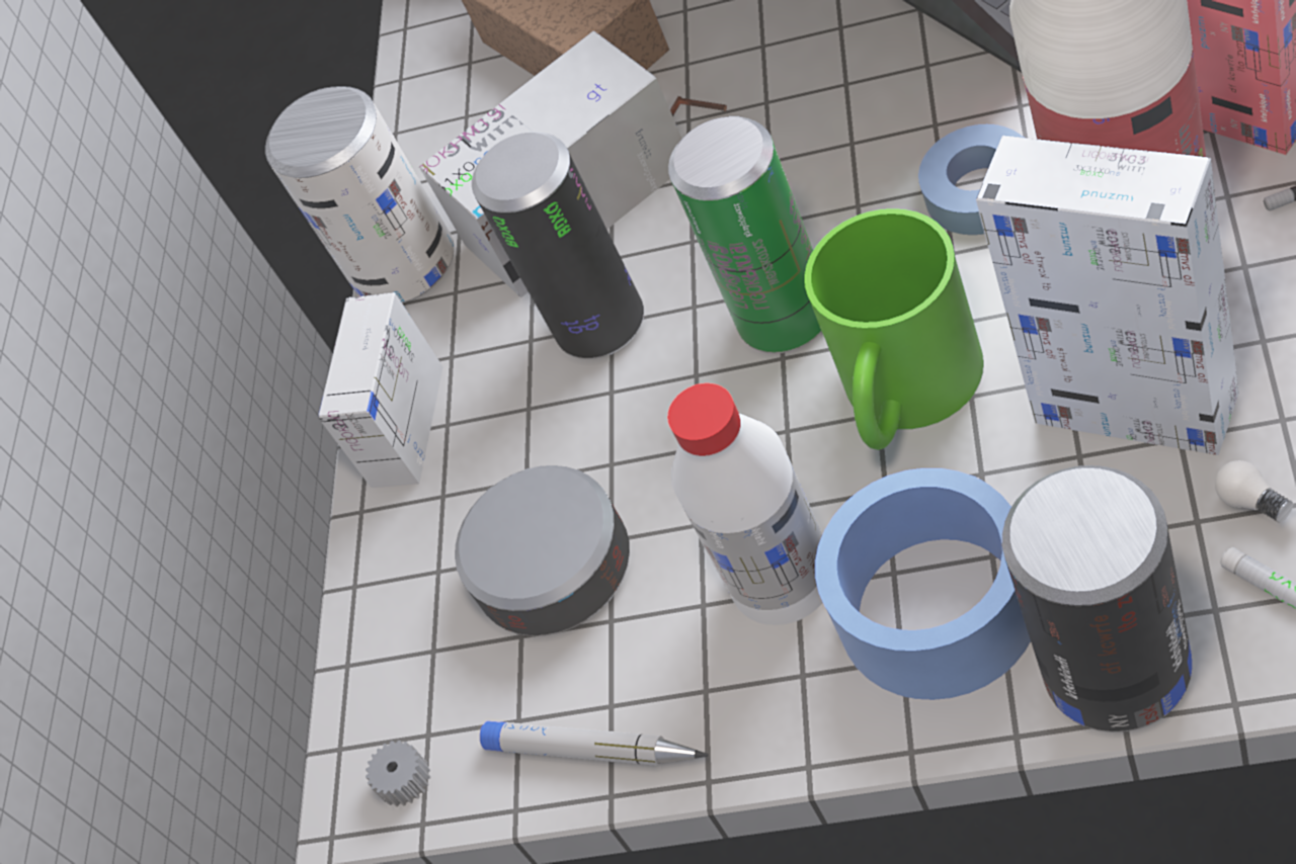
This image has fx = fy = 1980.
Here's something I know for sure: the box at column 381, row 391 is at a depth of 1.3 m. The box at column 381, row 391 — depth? 1.3 m
